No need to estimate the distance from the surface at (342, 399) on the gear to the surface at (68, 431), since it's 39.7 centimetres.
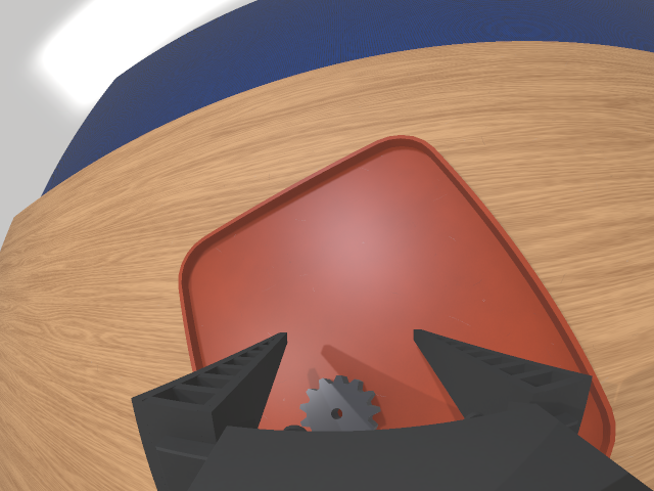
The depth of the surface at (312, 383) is 21.2 centimetres.
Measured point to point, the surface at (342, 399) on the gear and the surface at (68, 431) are 39.7 centimetres apart.
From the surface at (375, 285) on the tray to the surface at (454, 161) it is 13.9 centimetres.
